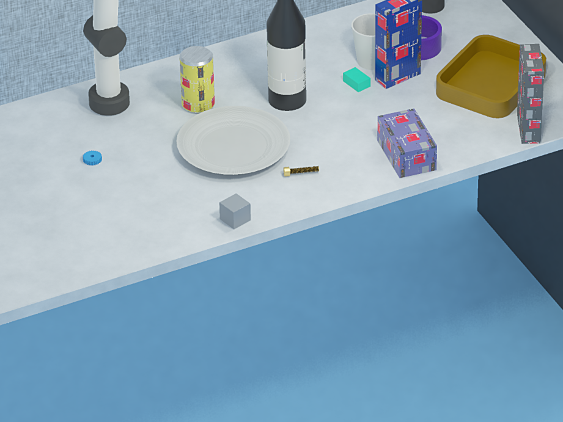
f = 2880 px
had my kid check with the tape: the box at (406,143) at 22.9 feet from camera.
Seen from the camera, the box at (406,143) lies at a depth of 22.9 feet.
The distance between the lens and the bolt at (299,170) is 23 feet.
